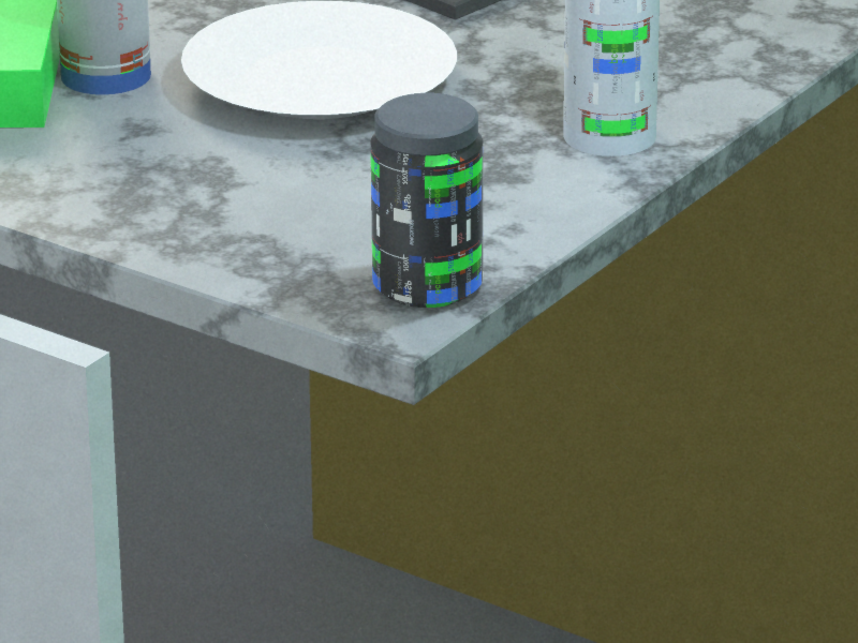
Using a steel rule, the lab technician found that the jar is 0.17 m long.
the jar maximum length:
0.17 m
